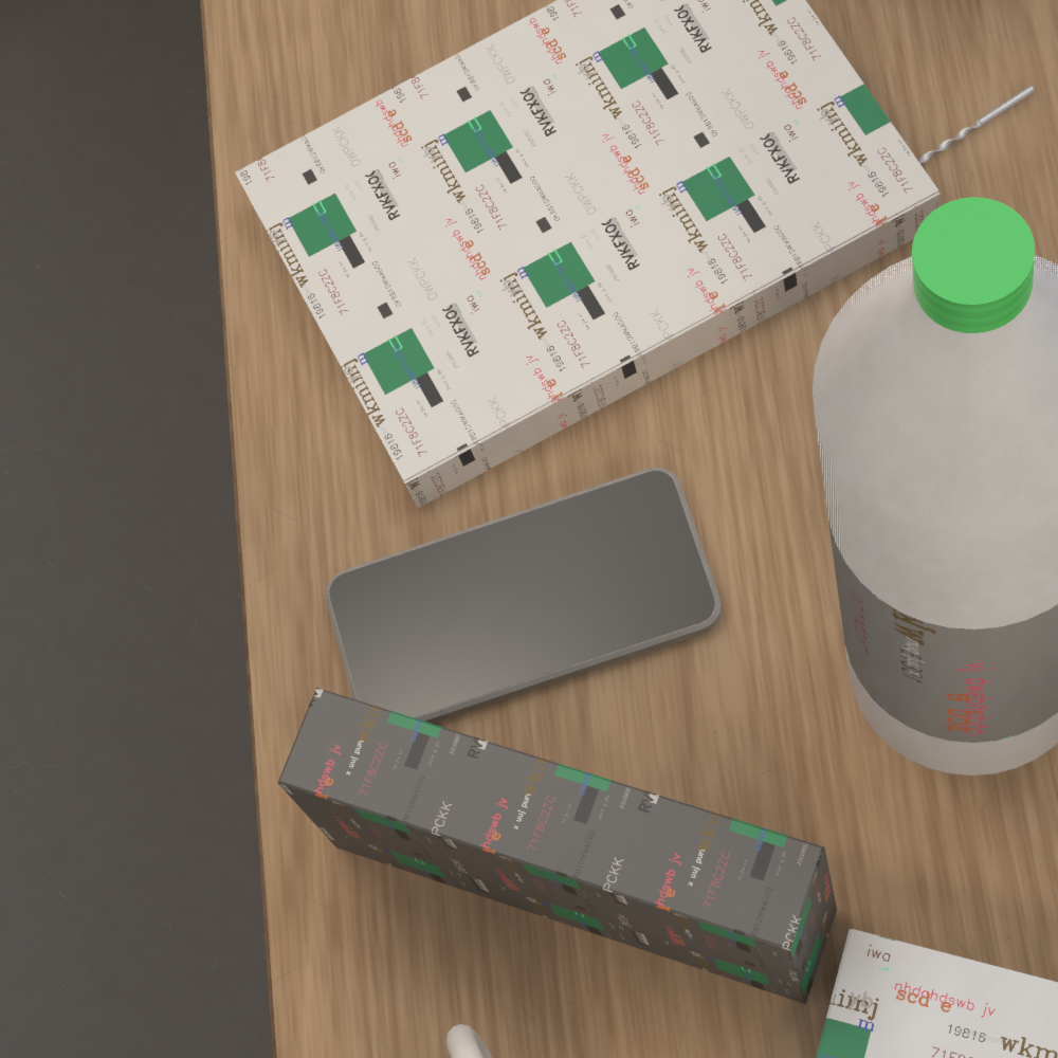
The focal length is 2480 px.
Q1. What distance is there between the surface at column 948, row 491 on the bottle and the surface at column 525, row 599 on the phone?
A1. 0.29 meters or so.

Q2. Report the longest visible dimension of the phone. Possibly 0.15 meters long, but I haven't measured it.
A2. My estimate is 0.14 meters.

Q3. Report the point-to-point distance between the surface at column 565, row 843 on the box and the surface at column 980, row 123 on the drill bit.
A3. Approximately 0.354 meters.

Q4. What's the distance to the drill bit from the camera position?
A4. Around 0.976 meters.

